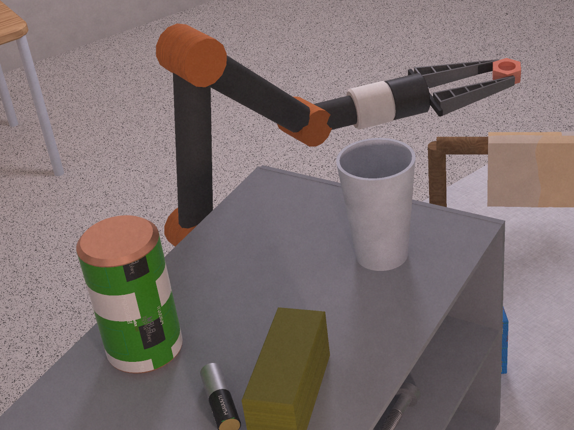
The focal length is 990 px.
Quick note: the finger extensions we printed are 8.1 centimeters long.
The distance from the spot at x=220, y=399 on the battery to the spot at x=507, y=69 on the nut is 82.5 centimeters.
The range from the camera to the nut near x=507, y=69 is 141.7 centimeters.
